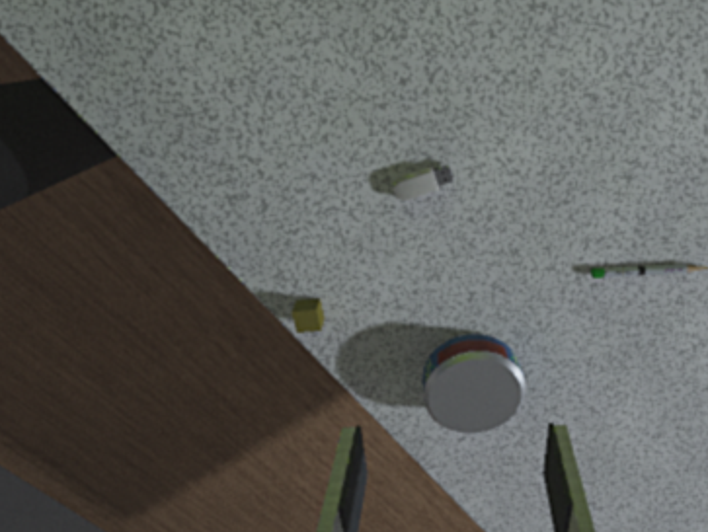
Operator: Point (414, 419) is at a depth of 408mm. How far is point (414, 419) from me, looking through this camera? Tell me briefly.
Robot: Depth: 408mm.
